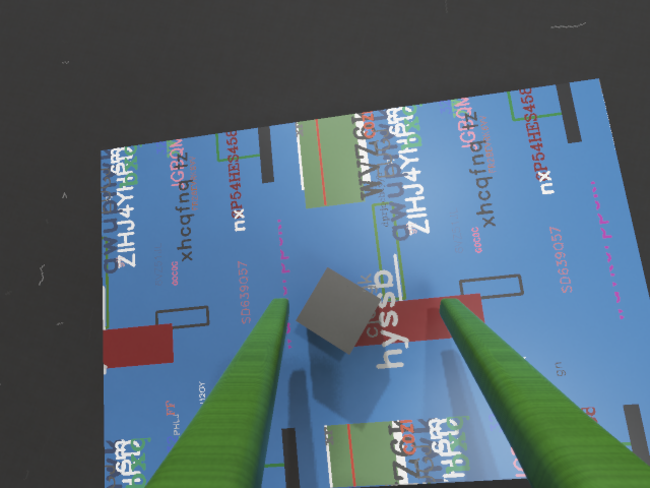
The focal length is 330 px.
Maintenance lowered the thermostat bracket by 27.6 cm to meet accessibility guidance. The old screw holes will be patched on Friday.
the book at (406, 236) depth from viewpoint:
14.6 cm
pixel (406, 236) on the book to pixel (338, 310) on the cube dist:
4.8 cm
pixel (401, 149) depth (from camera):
15.1 cm
